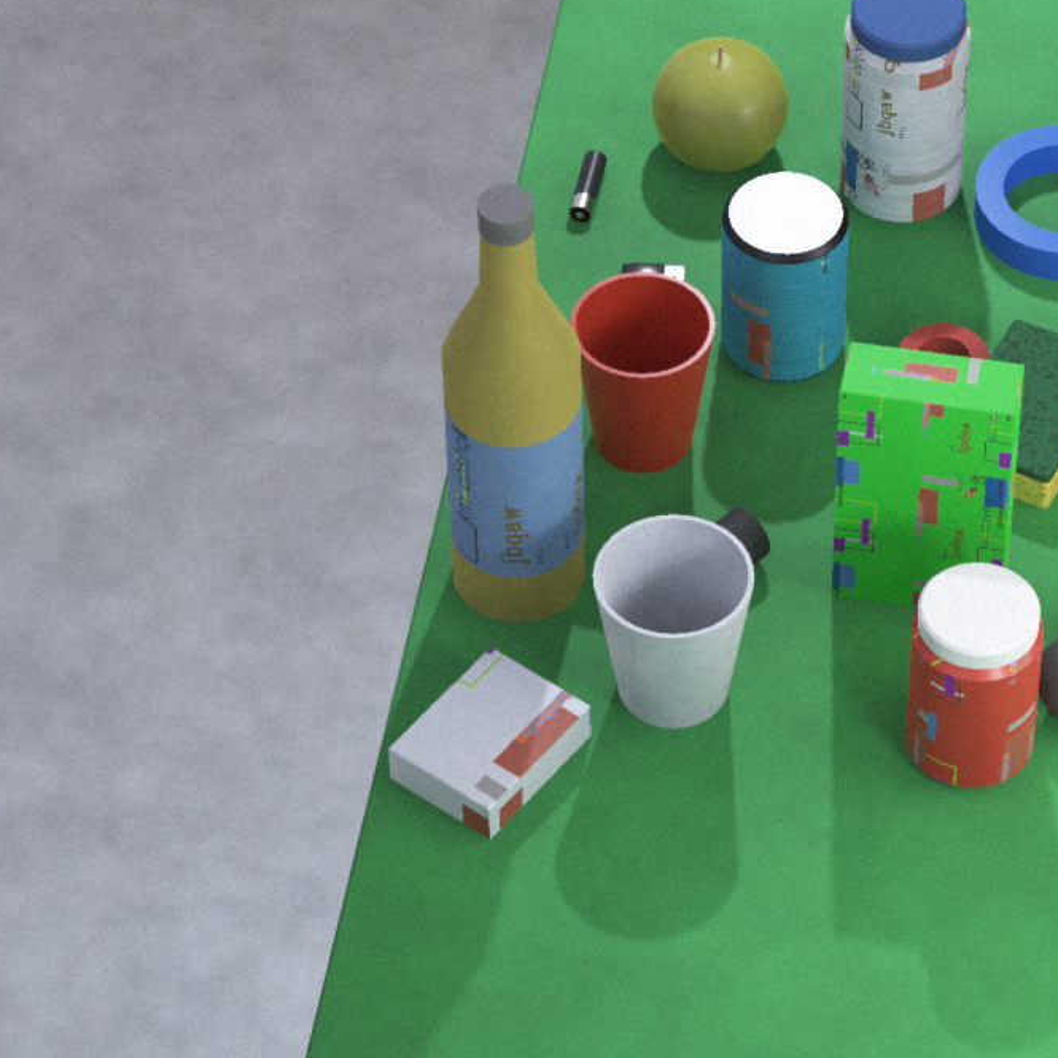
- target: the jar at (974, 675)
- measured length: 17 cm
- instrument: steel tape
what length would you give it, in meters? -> 0.17
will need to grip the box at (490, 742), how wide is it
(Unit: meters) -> 0.13
